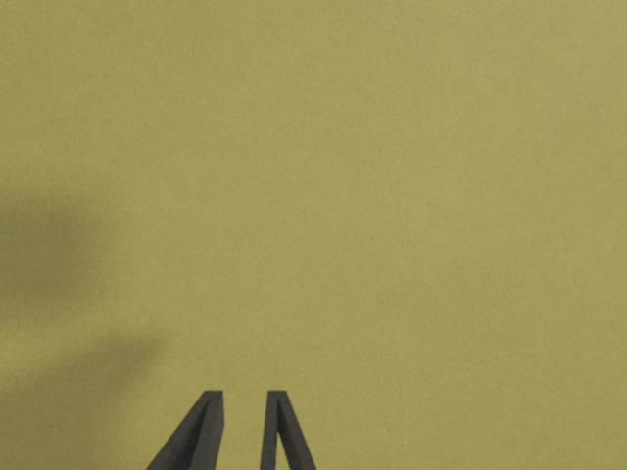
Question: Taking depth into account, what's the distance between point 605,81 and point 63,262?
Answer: Close to 20.8 cm.

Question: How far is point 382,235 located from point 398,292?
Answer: It's about 2.5 cm.

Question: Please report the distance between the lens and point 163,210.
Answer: Roughly 18.2 cm.

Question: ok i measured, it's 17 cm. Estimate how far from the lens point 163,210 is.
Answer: You said it's 17 cm.

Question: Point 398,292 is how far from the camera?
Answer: The depth is 18 cm.

